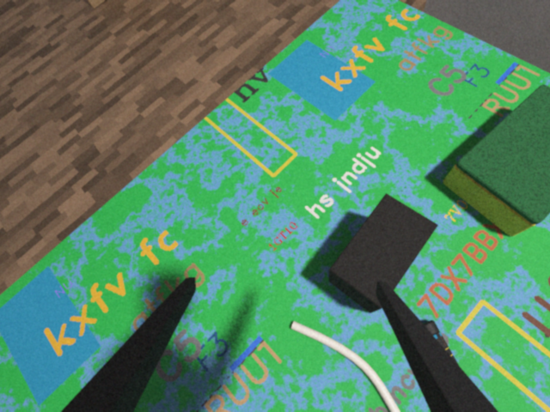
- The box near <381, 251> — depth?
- ~0.222 metres
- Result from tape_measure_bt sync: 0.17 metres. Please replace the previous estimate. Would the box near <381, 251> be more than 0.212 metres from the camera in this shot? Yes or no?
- no
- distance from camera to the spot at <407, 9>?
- ~0.292 metres
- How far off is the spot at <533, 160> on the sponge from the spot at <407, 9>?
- ~0.188 metres
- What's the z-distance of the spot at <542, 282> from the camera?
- ~0.193 metres
